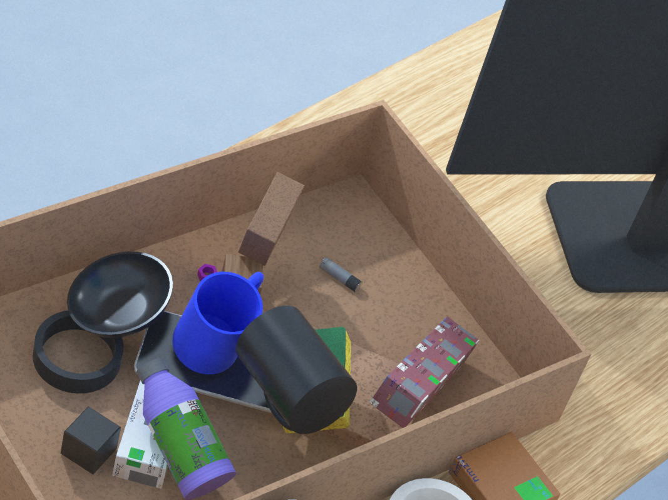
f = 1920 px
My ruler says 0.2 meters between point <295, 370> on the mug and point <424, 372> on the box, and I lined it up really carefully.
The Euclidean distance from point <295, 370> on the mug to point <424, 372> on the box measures 0.2 meters.
